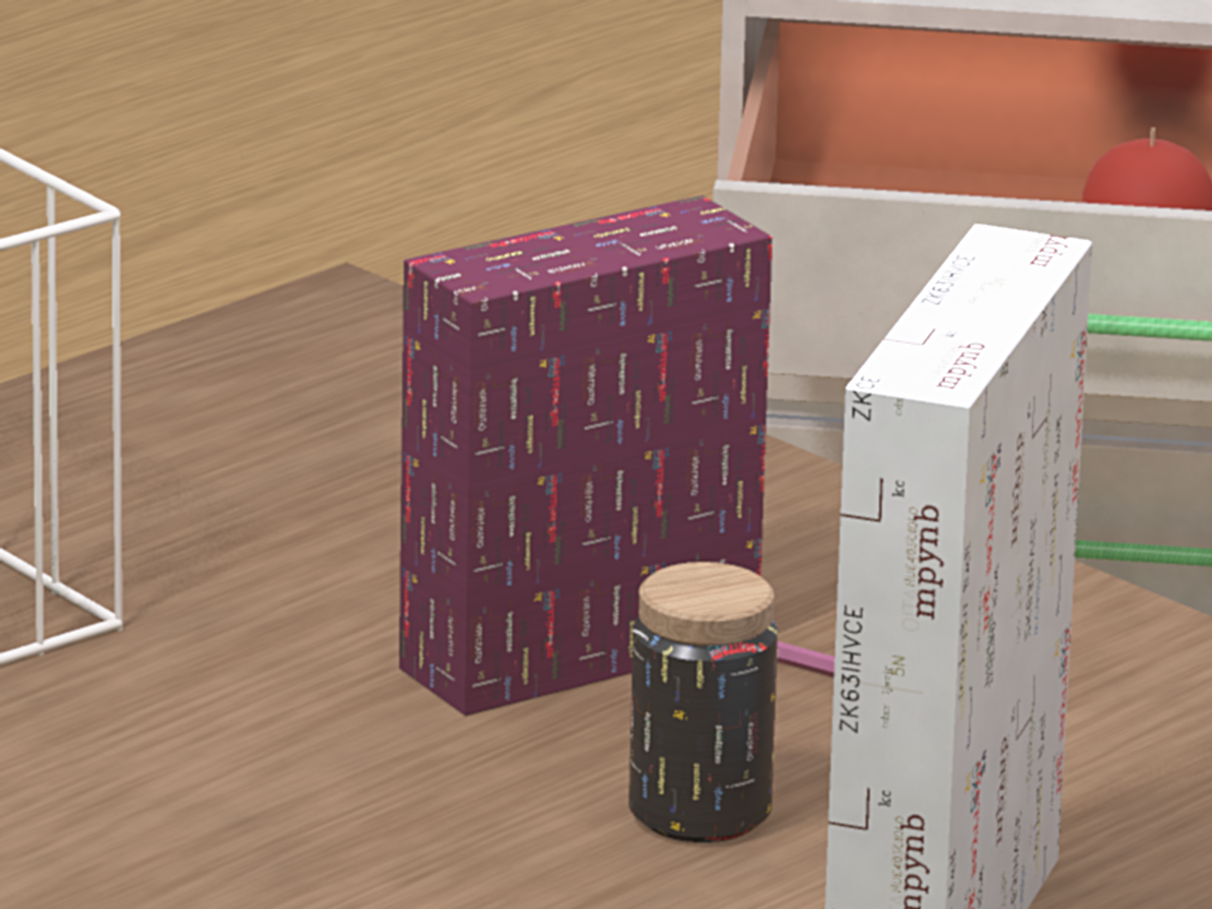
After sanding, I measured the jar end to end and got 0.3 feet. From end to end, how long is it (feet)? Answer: No need to estimate: it's 0.3 feet.
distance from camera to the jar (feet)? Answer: 7.7 feet from the camera.
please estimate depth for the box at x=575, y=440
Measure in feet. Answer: 8 feet from the camera.
